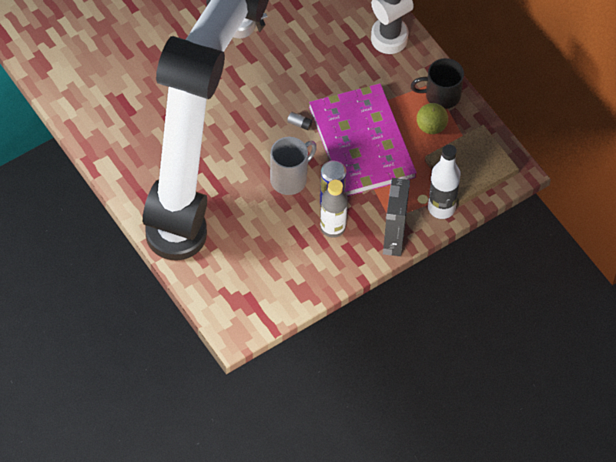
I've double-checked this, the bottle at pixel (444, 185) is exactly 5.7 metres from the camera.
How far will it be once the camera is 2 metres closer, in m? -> 3.7 metres
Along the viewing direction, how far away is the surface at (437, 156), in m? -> 5.89 metres
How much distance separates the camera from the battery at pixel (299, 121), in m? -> 5.93 metres
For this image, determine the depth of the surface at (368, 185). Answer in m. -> 5.85 metres
